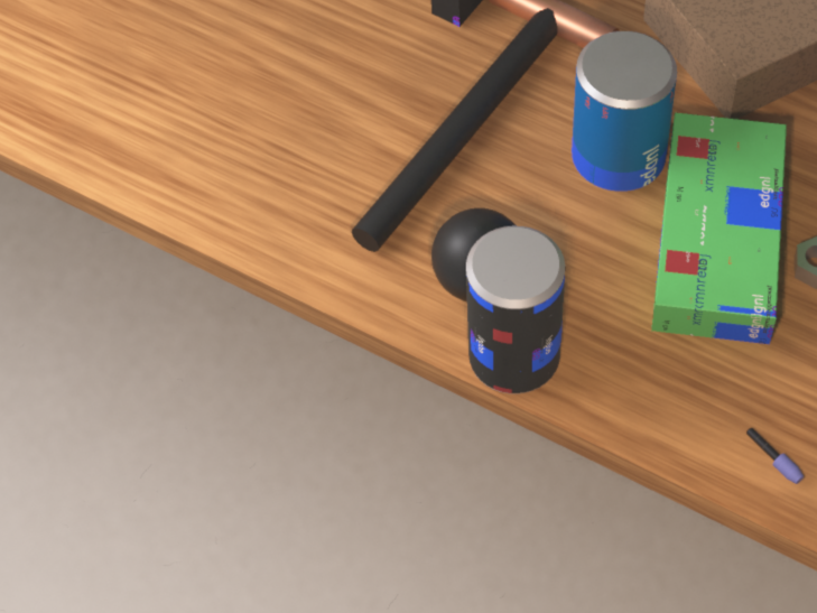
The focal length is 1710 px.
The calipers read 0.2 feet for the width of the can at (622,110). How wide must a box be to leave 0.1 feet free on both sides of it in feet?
0.4
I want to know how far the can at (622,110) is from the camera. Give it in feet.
3.5
